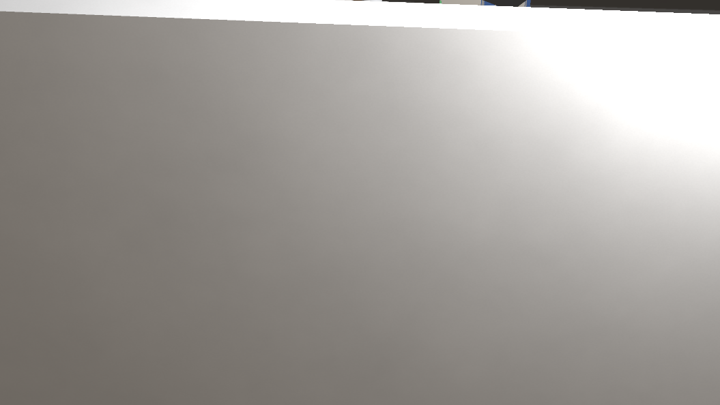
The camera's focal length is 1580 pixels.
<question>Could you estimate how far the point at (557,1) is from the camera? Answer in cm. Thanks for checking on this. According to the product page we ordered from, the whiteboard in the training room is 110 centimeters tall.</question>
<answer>Depth: 135 centimetres.</answer>
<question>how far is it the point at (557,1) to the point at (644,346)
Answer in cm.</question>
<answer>My estimate is 62.2 centimetres.</answer>
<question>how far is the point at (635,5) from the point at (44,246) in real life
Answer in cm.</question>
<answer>It comes to 73.2 centimetres.</answer>
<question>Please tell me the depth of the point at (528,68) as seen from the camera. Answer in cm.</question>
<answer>Roughly 68.1 centimetres from the viewpoint.</answer>
